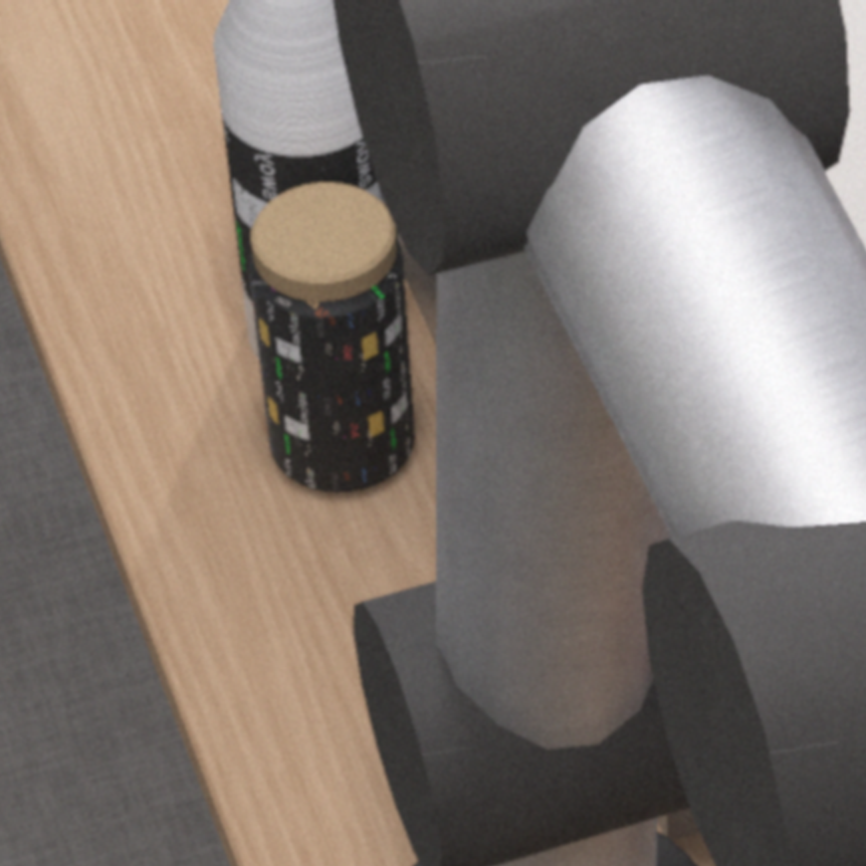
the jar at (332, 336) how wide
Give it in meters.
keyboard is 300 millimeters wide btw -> Approximately 0.07 meters
